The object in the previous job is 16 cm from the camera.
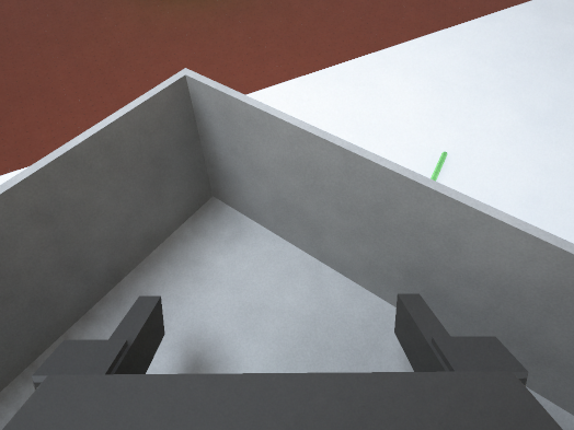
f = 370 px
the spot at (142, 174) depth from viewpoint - 15 cm.
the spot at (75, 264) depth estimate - 15 cm.
